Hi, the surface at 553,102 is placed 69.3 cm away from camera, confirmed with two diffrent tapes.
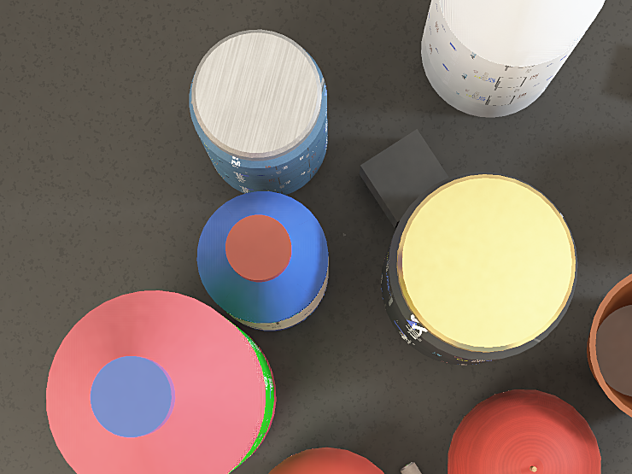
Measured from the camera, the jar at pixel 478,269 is 57.9 cm away.
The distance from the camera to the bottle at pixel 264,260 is 56.9 cm.
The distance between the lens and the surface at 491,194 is 58.1 cm.
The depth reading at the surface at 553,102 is 69.3 cm.
